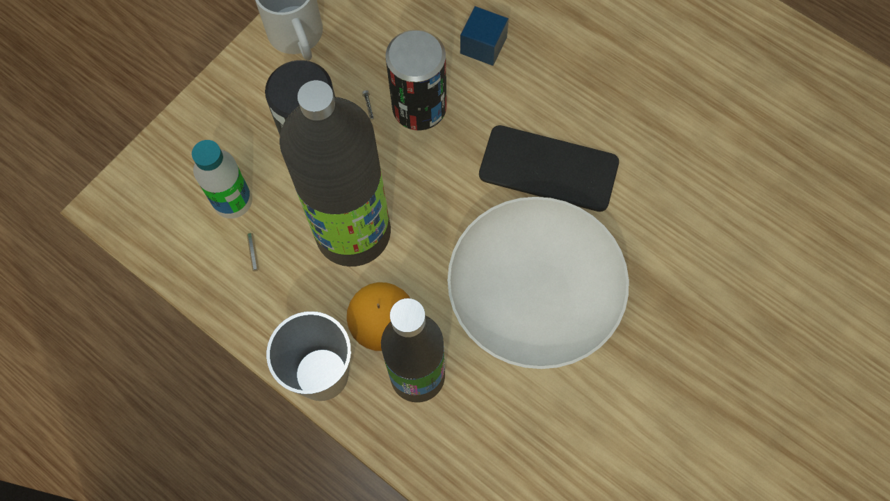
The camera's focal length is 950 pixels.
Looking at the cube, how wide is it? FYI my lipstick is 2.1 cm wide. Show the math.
Depth ≈ 113.5 cm
Edge pixels: (464, 28), (503, 43)
Size in the image = √((503 - 464)² + (43 - 28)²) = 42 px
Physical size = depth · size in the image / focal length = 113.5 · 42 / 950 = 5.0 cm
